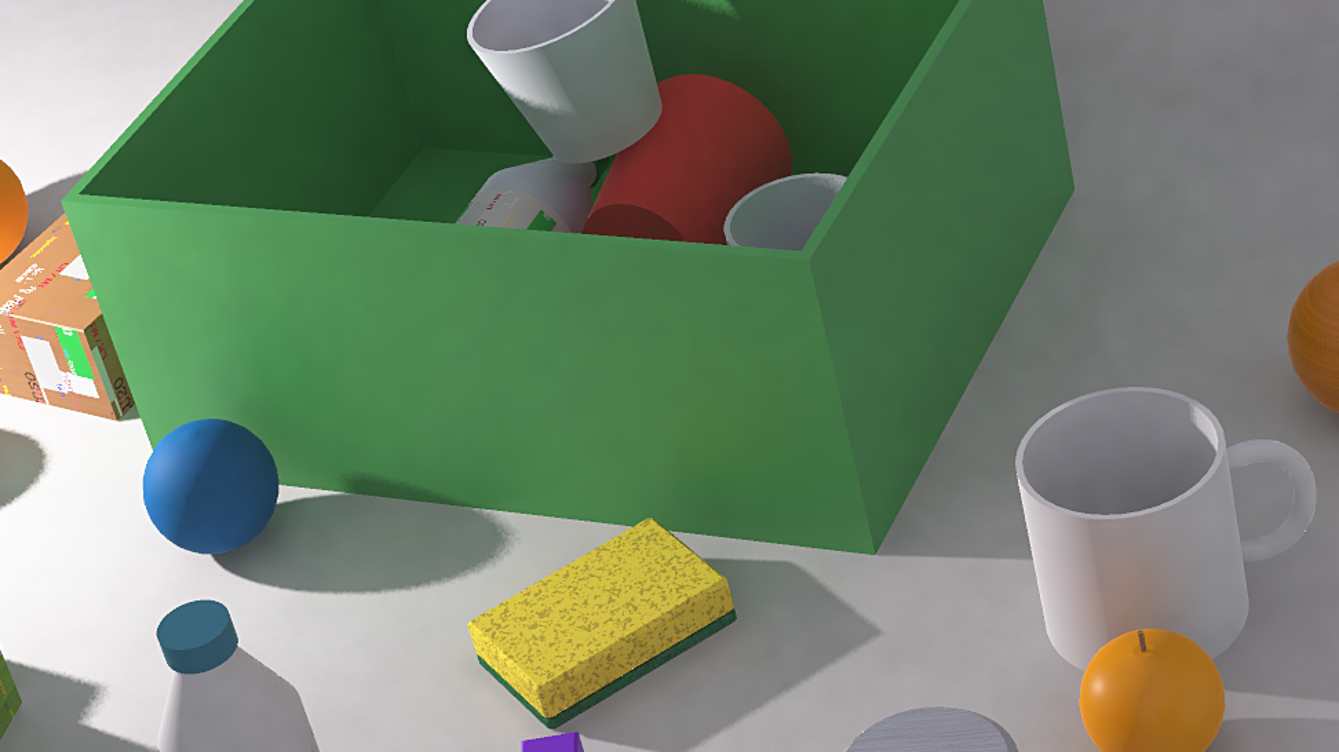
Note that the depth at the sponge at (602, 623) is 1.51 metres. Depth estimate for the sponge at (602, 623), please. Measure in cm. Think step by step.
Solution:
Distance from the camera ~ 151.0 cm (from the question)
So the depth is 151.0 cm.
